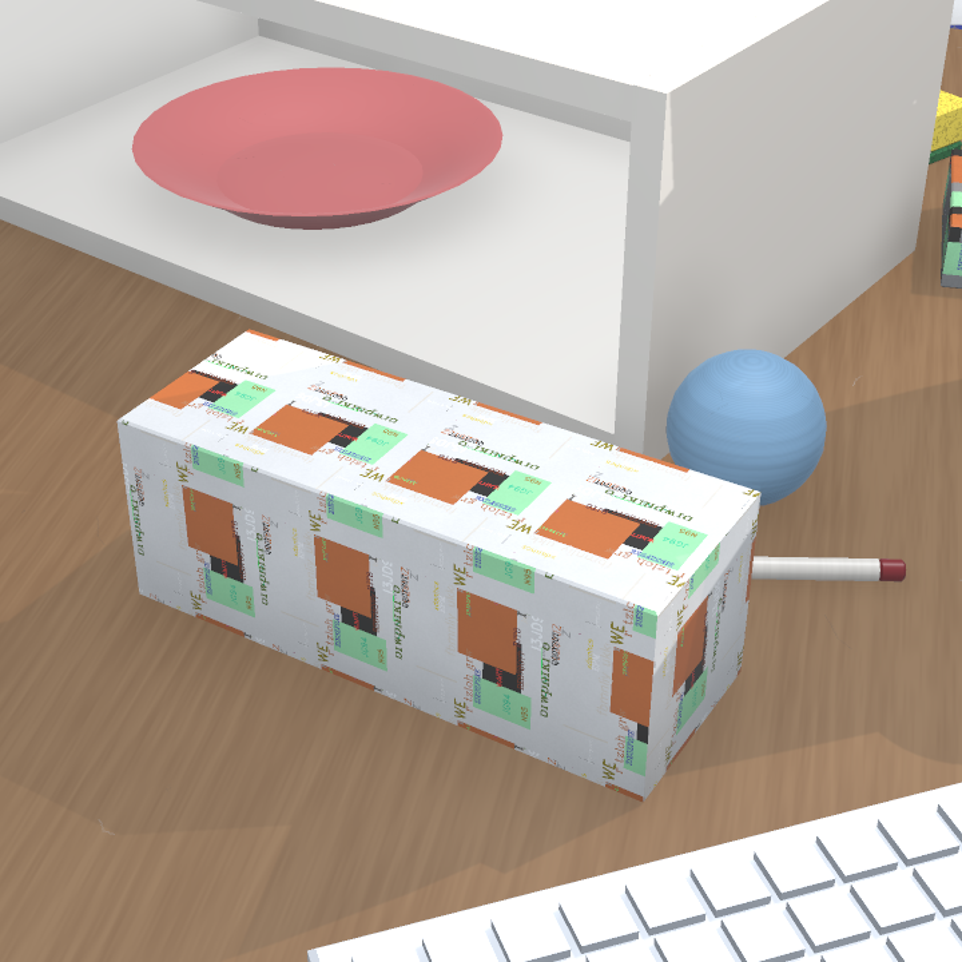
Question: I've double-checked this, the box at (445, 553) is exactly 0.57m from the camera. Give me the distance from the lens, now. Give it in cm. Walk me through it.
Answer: Depth ≈ 57.0 cm, as given
Answer: 57.0 cm
